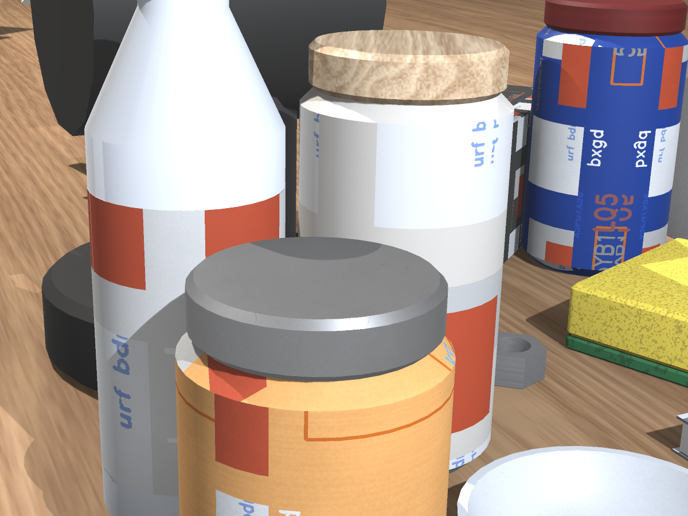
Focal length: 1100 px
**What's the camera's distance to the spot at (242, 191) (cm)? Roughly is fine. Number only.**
31

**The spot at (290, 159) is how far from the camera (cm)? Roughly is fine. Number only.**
45

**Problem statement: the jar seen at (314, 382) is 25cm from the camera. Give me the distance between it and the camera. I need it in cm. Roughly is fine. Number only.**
25

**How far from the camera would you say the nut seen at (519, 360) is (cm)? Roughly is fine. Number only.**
45

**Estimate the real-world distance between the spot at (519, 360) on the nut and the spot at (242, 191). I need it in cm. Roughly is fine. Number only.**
18

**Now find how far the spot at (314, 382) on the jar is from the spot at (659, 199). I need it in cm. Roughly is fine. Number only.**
37

